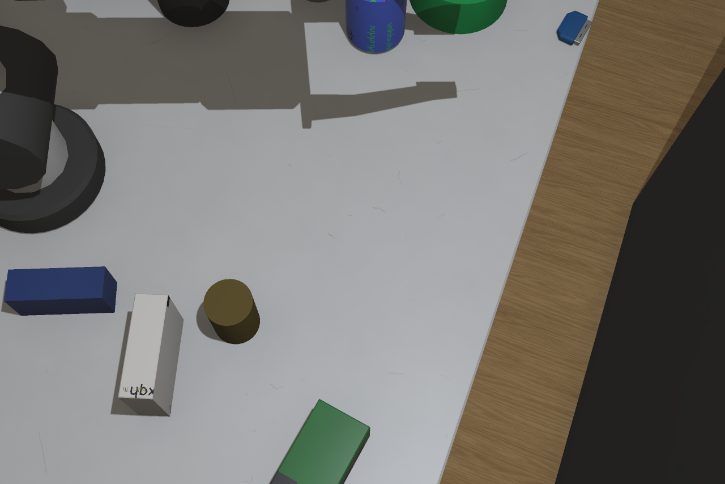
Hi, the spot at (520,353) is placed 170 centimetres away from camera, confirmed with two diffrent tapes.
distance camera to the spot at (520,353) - 170 centimetres
